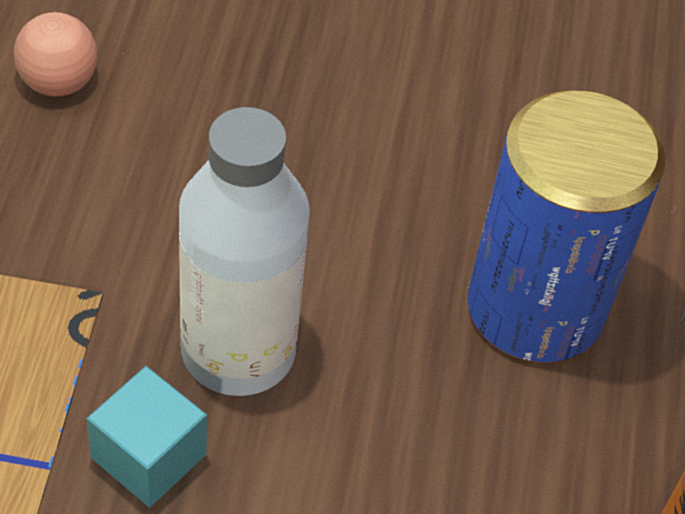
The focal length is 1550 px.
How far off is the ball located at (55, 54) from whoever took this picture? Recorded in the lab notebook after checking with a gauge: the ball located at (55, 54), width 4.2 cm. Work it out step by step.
True size ~ 4.2 cm, as given
Edges: (14, 54), (96, 54)
Size in the image = 96 - 14 = 82 px
Depth = focal length * true size / size in the image = 1550 * 4.2 / 82 = 79.4 cm
